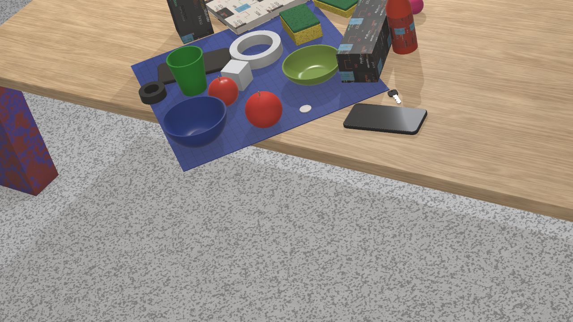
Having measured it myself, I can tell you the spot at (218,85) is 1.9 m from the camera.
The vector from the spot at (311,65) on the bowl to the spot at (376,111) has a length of 0.2 m.
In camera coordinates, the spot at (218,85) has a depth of 1.9 m.
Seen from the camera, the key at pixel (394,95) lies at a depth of 1.8 m.
